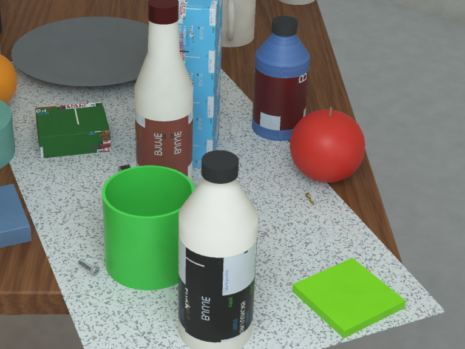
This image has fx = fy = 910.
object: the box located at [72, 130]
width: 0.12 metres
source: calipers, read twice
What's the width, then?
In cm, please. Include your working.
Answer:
Actual size ≈ 12.0 cm (given)
No estimate is needed, so the answer is 12.0 cm.
